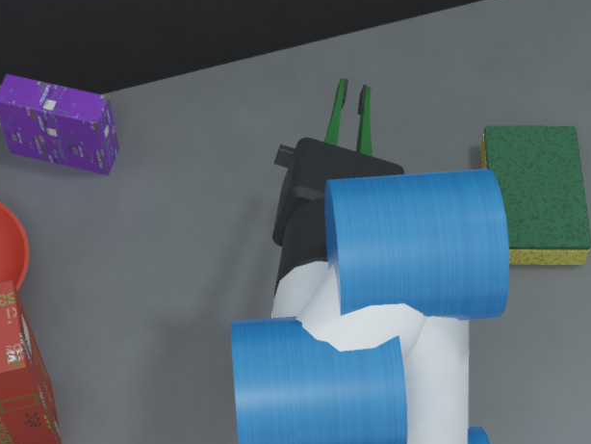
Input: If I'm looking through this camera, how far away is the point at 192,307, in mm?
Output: approximately 970 mm
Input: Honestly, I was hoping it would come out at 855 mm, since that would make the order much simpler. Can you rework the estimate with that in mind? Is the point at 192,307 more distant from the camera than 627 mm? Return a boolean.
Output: true
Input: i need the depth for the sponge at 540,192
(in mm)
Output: approximately 991 mm
